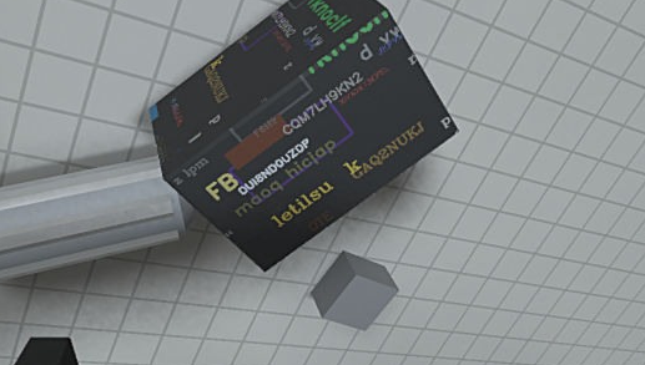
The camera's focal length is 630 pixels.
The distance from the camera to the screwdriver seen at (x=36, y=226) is 5.9 inches.
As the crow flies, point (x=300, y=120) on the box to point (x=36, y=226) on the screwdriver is 2.7 inches.
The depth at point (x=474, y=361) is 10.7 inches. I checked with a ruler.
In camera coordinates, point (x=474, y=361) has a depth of 10.7 inches.
